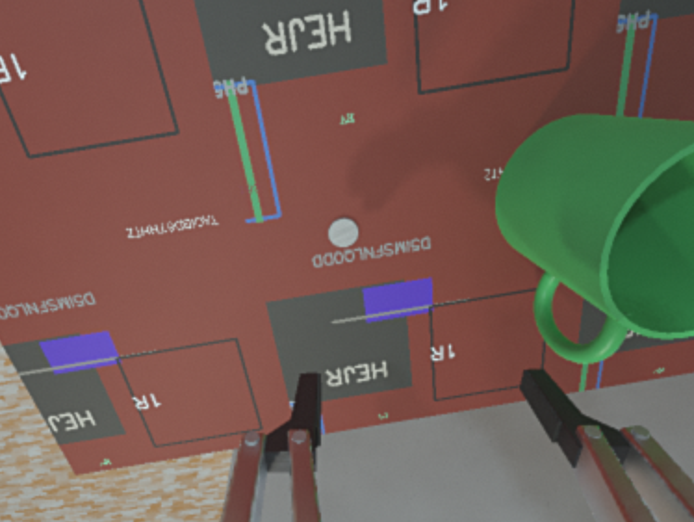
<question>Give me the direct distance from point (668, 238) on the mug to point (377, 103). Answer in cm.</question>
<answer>17.6 cm.</answer>
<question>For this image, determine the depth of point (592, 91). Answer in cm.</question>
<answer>24.2 cm.</answer>
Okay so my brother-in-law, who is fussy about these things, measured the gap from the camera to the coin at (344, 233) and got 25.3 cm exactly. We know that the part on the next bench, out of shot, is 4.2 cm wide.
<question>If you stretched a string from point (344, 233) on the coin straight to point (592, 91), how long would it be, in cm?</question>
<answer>15.9 cm.</answer>
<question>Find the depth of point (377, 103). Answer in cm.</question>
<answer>23 cm.</answer>
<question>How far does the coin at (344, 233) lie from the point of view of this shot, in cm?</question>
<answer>25.3 cm.</answer>
